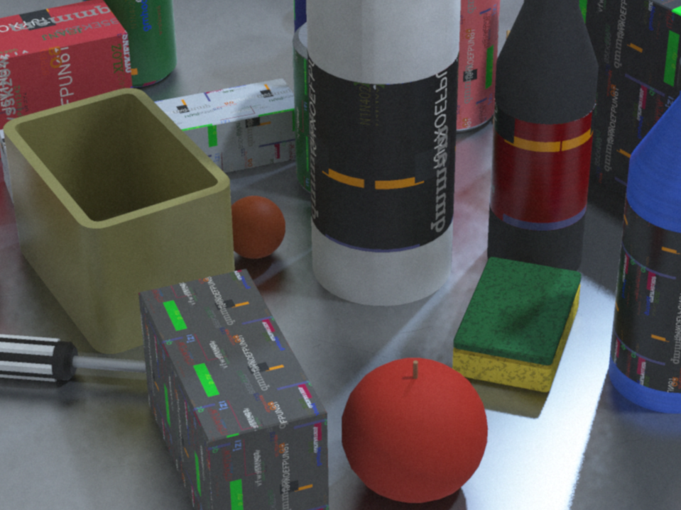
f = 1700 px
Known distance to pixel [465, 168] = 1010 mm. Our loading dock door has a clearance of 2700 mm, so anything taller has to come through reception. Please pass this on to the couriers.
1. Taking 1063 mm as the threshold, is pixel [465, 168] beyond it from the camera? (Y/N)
N
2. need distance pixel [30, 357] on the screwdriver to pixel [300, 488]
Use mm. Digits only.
175
